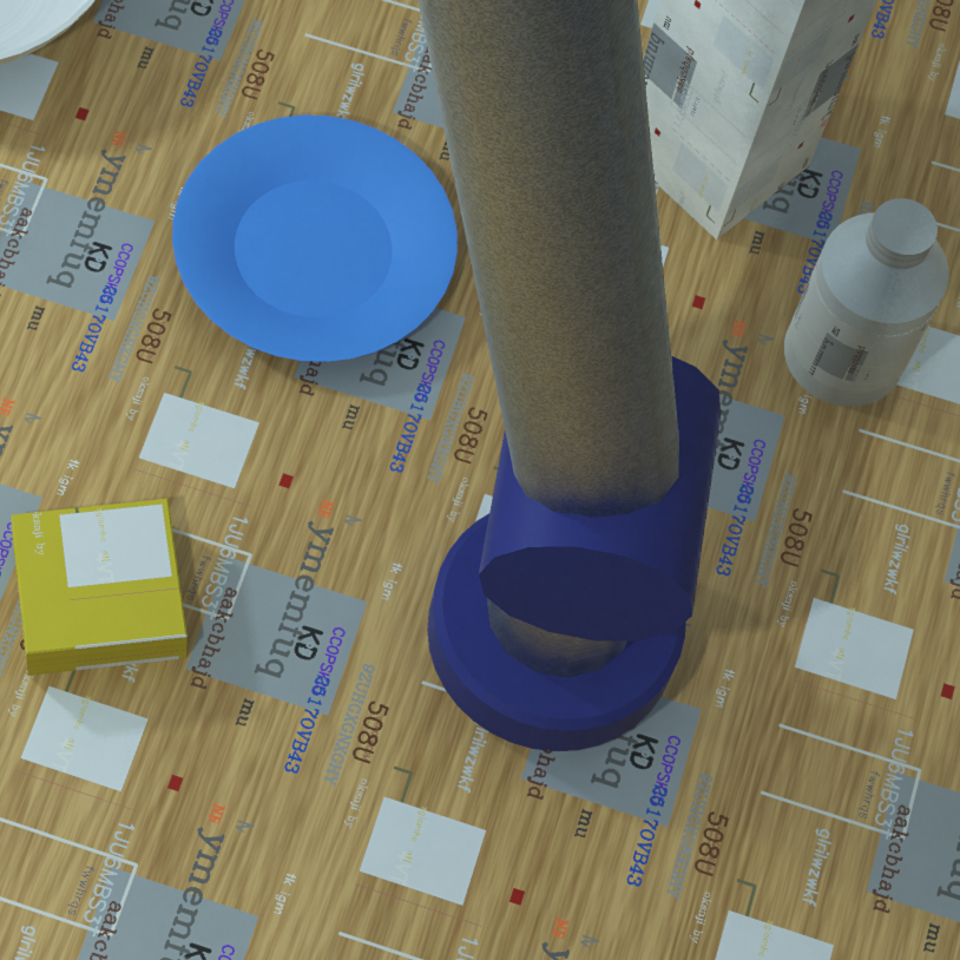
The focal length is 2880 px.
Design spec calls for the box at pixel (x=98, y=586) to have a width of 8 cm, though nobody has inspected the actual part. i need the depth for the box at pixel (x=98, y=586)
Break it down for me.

True size ≈ 7.4 cm
Endpoints: (18, 595), (178, 577)
Size in the image = sqrt((178 - 18)^2 + (595 - 577)^2) = 161 px
Depth = focal length * true size / size in the image = 2880 * 7.4 / 161 = 132.4 cm
